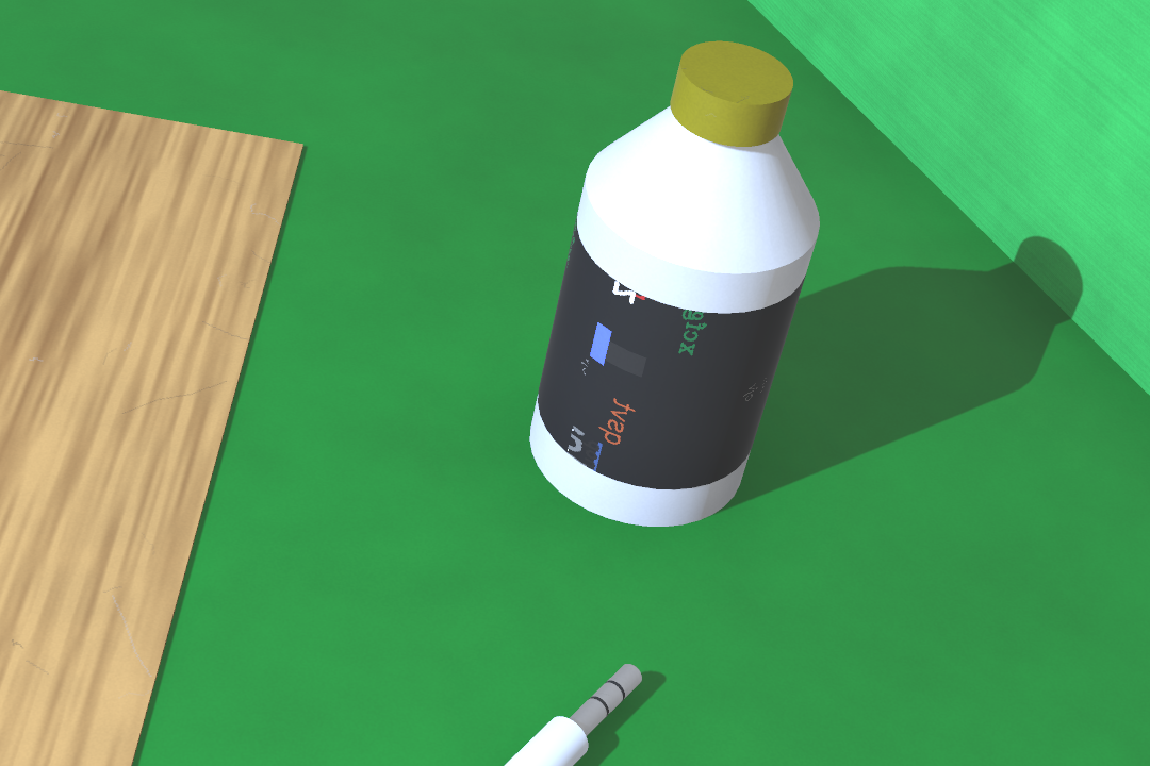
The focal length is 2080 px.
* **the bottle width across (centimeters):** 6.3
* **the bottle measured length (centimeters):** 14.2
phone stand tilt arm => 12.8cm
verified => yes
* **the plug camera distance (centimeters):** 52.2
